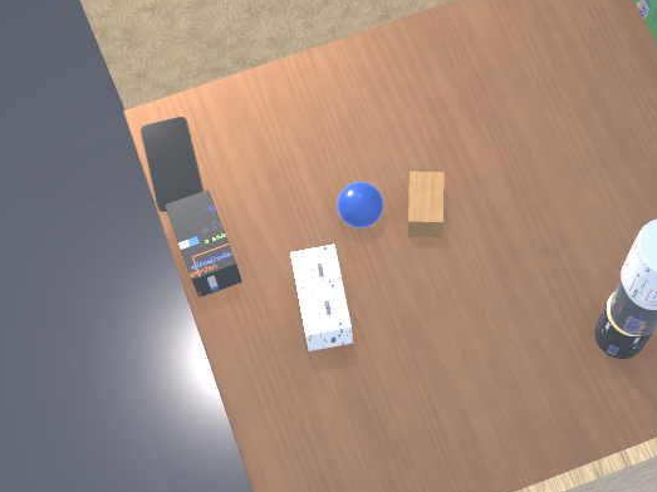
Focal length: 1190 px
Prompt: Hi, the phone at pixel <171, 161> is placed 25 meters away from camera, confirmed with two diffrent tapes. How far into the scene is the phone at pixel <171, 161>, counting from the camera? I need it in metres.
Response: That 25 meters doesn't fit this picture. I'd estimate 1.8 meters.

